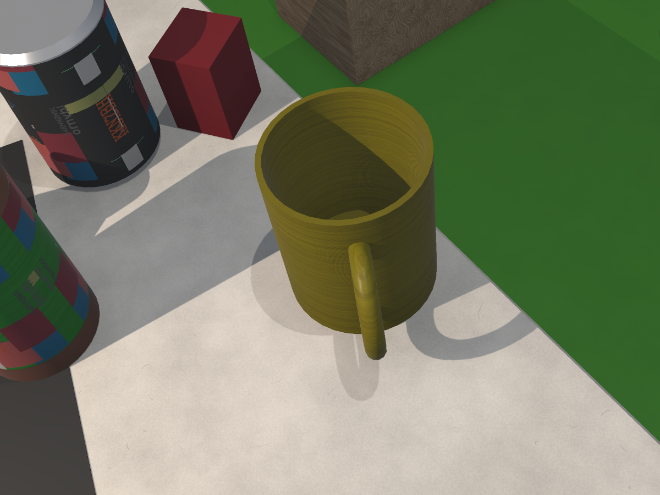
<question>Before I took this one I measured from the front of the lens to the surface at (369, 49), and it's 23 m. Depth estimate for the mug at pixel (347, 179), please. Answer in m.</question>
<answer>0.436 m</answer>
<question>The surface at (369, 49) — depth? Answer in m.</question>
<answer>I think there's been a mix-up: it looks like 1.56 m, not 23 m.</answer>
